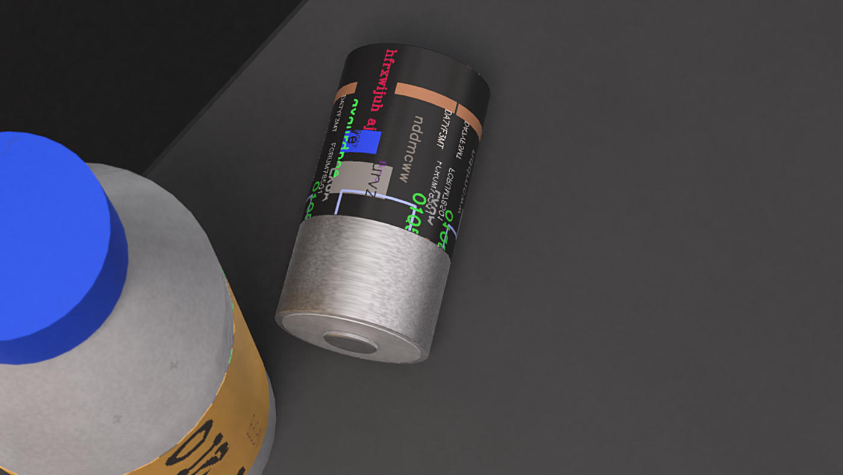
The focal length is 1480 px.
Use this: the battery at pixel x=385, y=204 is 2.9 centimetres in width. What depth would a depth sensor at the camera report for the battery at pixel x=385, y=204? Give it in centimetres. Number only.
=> 27.1
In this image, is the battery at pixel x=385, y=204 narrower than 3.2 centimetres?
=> yes
